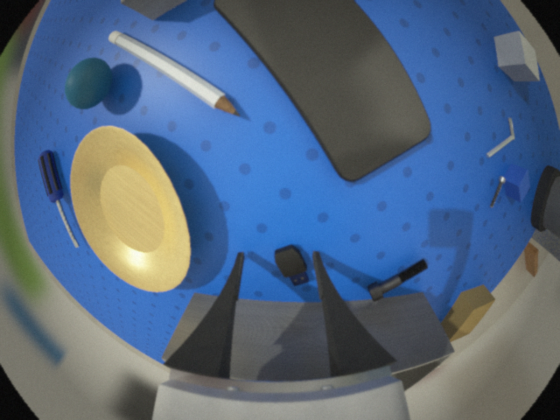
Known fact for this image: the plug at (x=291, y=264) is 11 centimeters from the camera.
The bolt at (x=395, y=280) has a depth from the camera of 11 centimeters.
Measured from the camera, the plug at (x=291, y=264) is 11 centimeters away.
